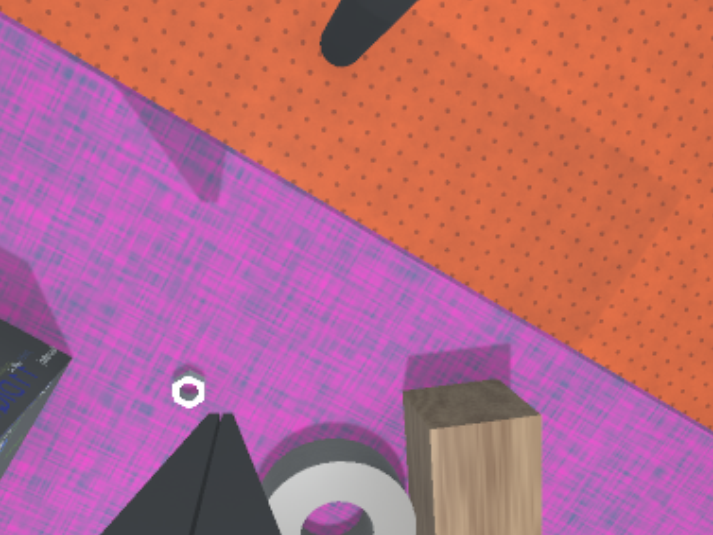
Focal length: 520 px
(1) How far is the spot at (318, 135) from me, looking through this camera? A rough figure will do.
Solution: The camera is 109 cm from the spot at (318, 135).
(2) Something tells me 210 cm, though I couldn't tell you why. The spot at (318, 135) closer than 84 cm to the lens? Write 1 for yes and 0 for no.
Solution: 0
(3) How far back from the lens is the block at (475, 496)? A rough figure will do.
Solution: Roughly 21 cm from the viewpoint.
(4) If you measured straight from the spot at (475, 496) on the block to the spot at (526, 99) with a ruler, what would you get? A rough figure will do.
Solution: It's about 110 cm.
